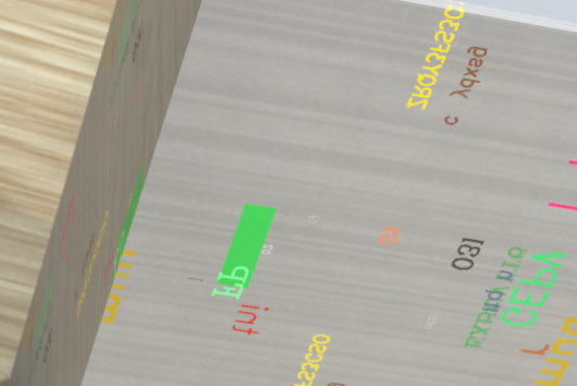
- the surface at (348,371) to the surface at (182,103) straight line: 61mm
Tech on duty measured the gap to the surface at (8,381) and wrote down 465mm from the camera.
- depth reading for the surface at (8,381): 465mm
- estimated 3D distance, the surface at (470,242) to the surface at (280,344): 34mm
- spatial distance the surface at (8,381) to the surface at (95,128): 79mm
